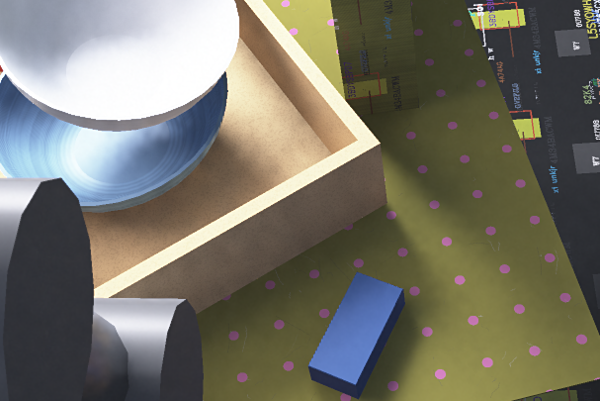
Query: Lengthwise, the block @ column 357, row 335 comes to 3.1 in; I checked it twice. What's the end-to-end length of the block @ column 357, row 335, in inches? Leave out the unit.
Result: 3.1
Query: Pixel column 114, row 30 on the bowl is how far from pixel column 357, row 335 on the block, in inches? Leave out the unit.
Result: 12.1
